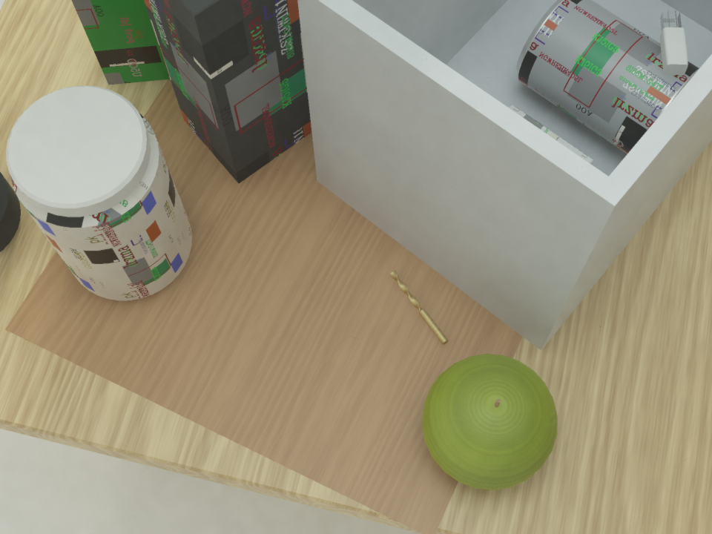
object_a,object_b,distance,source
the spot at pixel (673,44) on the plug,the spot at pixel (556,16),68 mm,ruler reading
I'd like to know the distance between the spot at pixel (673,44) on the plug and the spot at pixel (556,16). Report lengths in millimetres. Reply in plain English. Using the given value, 68 mm.
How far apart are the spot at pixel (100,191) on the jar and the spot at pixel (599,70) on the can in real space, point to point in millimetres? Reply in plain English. It comes to 290 mm.
